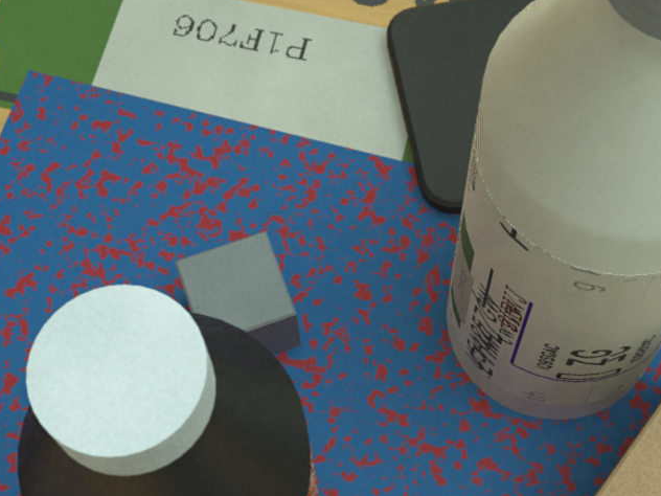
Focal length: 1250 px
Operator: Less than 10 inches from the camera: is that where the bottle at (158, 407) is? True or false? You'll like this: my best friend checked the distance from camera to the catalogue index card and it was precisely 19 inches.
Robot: true
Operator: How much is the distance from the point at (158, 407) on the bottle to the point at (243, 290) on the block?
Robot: 6.3 inches
